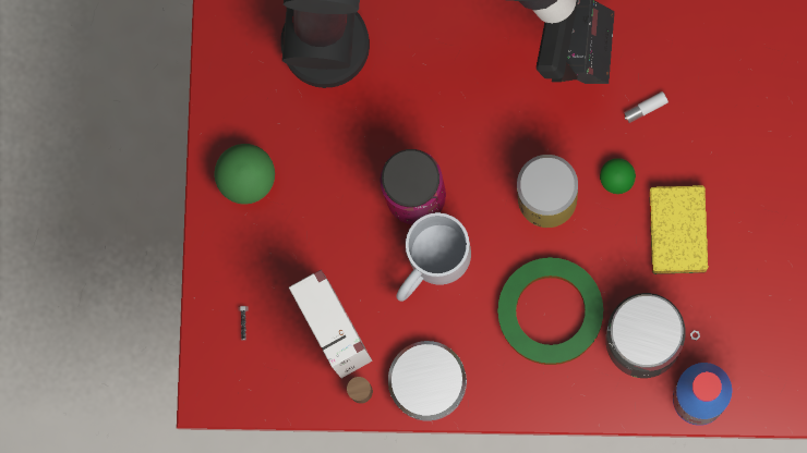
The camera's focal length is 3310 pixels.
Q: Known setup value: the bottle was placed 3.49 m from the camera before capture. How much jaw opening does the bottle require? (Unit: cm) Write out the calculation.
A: Distance from the camera: about 349.0 cm, as given
Opposite edges: (679, 382), (726, 406)
Apparent size = sqrt((726 - 679)^2 + (406 - 382)^2) = 53 px
Real size = distance from the camera * apparent size / focal length = 349.0 * 53 / 3310 = 5.6 cm
